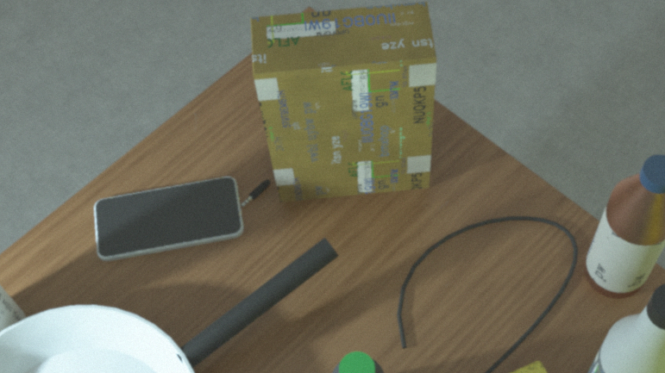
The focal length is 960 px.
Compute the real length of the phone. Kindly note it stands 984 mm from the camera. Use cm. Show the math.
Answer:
Depth = 98.4 cm (your figure)
Edges: (96, 231), (240, 205)
Size in the image = sqrt((240 - 96)^2 + (231 - 205)^2) = 146 px
Real size = depth * size in the image / focal length = 98.4 * 146 / 960 = 15.0 cm
